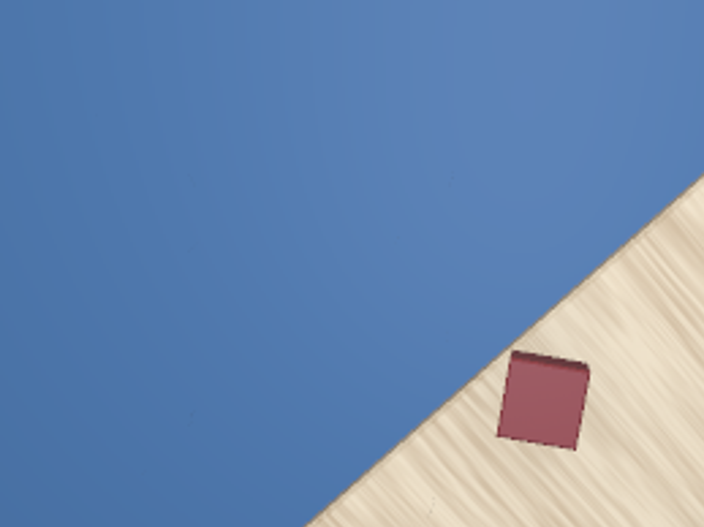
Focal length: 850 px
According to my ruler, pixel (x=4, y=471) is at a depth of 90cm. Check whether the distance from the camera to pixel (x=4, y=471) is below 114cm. yes
